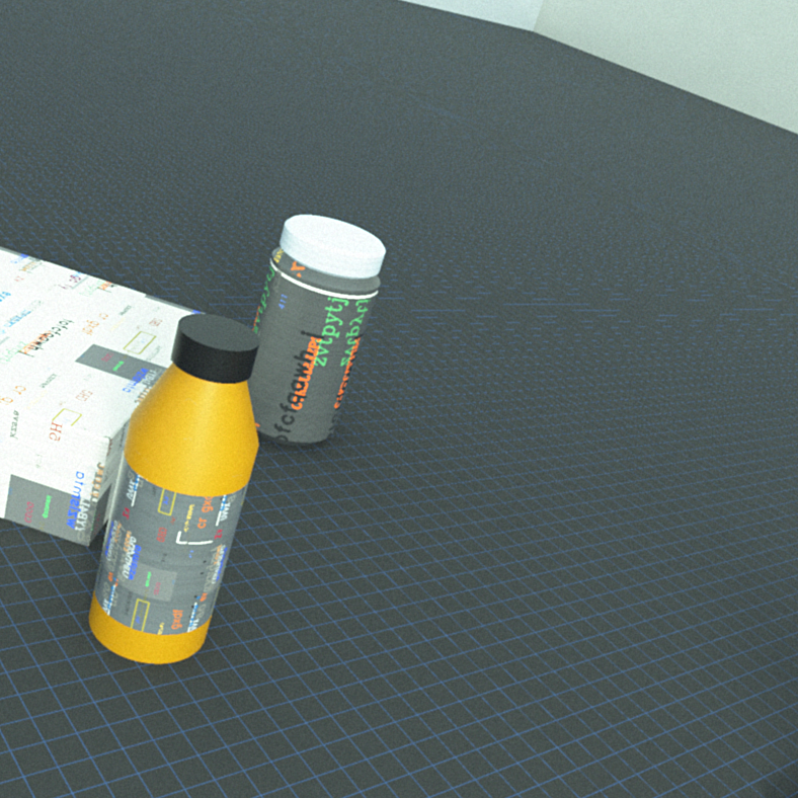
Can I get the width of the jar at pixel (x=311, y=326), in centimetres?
About 5.9cm
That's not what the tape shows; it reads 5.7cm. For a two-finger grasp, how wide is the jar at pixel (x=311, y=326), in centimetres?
5.7cm
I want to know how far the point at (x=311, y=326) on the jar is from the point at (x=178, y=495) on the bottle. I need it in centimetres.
About 20.1cm
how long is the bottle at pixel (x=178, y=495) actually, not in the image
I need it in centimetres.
About 13.5cm
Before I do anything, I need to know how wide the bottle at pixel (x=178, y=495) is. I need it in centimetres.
About 4.5cm
